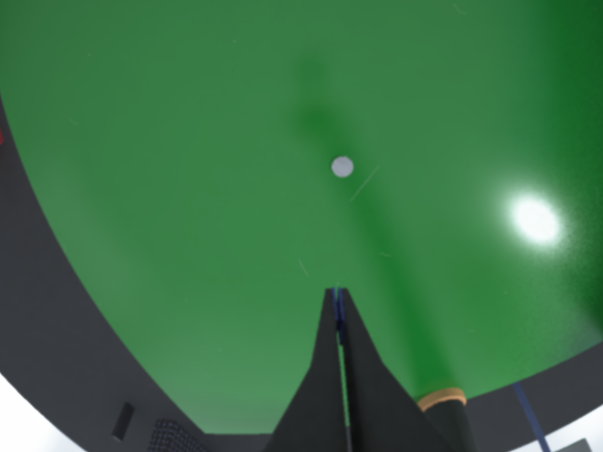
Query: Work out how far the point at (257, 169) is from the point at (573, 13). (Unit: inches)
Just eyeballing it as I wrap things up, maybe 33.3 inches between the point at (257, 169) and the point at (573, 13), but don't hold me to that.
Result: 14.9
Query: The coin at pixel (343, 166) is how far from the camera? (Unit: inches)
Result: 11
